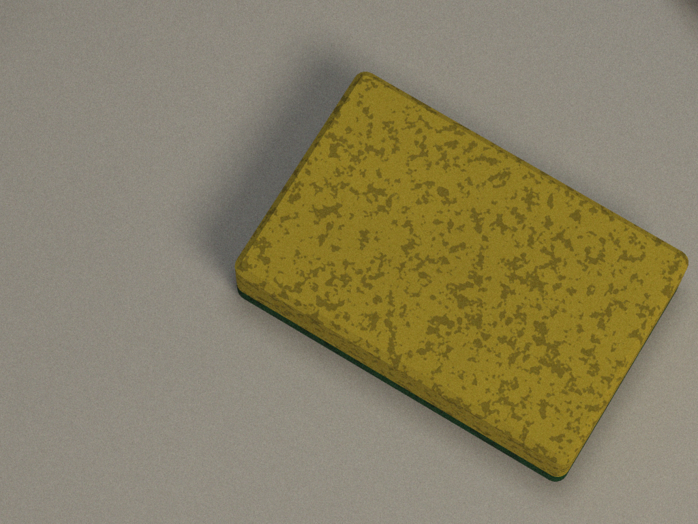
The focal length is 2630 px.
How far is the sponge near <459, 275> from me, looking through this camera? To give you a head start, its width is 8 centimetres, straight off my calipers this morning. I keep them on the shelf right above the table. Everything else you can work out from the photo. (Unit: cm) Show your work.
Real size = 8.0 cm (your figure)
Edge pixels: (390, 386), (524, 161)
Size in pixels = sqrt((524 - 390)^2 + (386 - 161)^2) = 262 px
Distance = focal length * real size / size in pixels = 2630 * 8.0 / 262 = 80.3 cm
